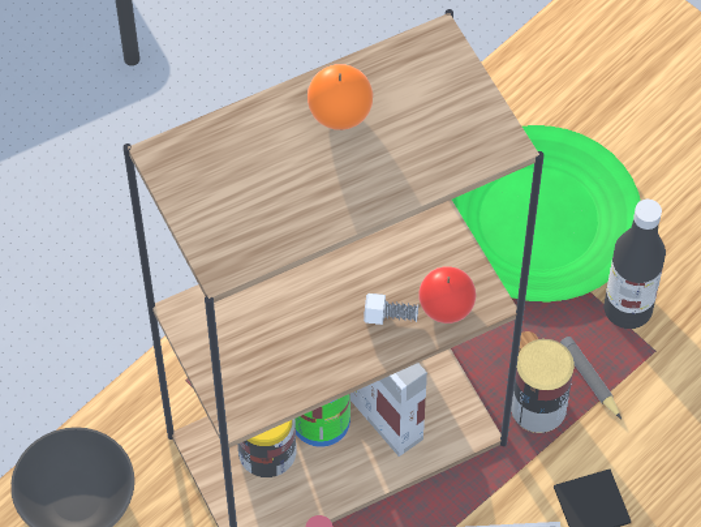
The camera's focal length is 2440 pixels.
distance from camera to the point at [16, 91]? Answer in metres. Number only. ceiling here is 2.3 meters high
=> 4.2
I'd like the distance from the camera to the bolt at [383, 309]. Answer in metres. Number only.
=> 2.57
